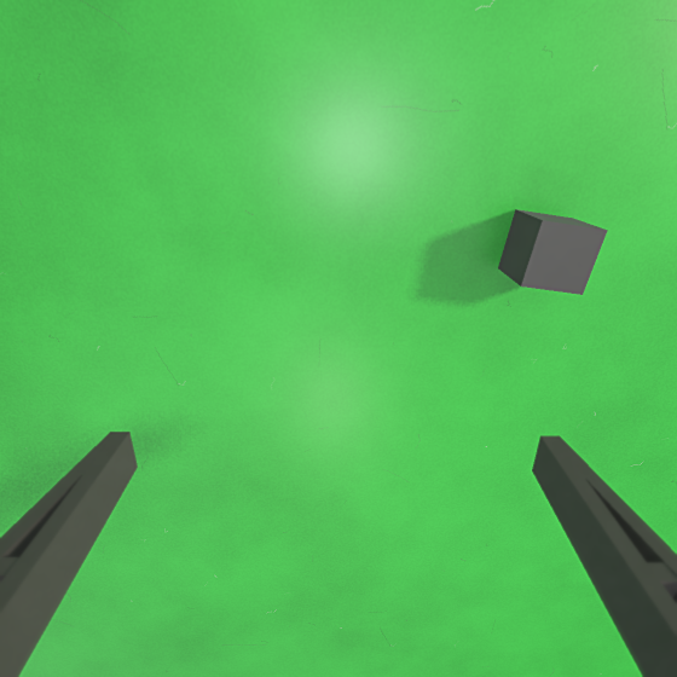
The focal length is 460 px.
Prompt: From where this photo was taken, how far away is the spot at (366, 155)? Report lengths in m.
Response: 0.119

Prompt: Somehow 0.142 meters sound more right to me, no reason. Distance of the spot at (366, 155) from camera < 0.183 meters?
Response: Yes.

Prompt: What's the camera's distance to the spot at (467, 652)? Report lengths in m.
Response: 0.209

